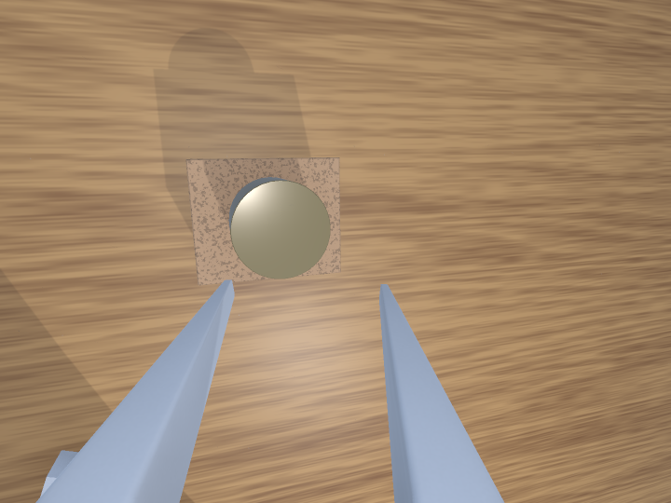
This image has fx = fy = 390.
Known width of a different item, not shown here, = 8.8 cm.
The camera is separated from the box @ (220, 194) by 26.3 cm.
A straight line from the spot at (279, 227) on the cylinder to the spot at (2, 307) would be 27.1 cm long.
